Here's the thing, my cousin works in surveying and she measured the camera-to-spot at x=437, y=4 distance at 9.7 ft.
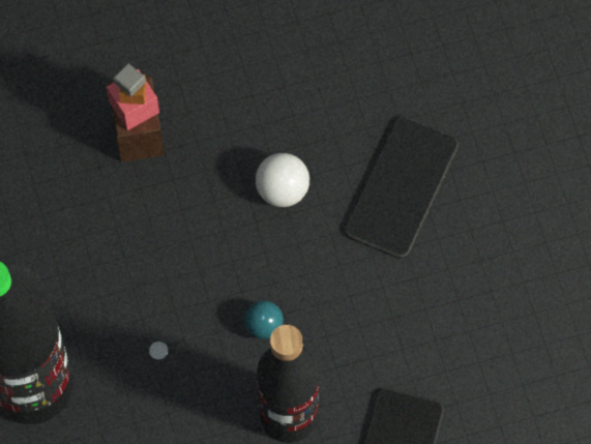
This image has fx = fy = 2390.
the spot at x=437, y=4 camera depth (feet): 9.7
